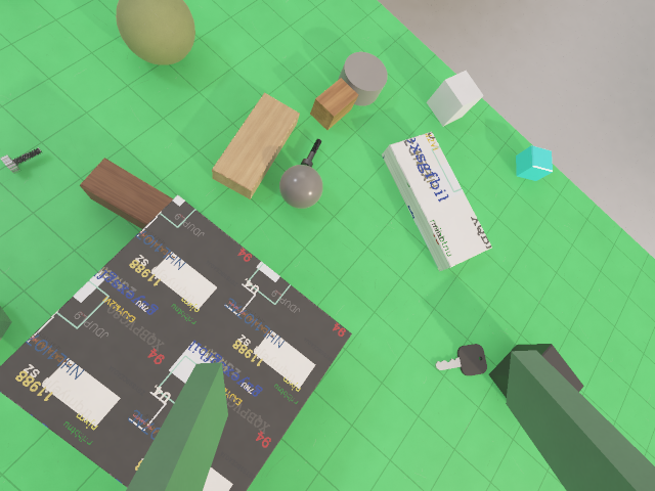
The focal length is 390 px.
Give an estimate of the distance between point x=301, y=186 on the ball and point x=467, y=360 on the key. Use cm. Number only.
22.6
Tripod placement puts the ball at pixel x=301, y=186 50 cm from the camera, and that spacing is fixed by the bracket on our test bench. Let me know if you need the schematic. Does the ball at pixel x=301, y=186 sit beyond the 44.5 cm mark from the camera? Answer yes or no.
Yes
